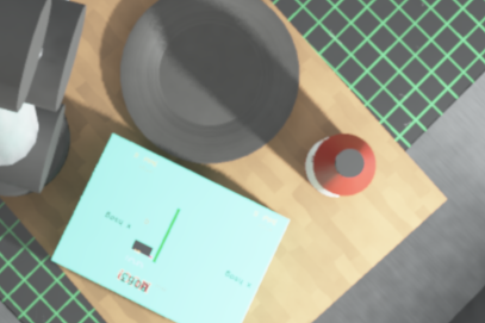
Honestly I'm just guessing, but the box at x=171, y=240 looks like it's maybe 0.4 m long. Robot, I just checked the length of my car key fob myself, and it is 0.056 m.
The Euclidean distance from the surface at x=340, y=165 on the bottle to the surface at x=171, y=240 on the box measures 0.2 m.
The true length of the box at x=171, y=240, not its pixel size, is 0.2 m.
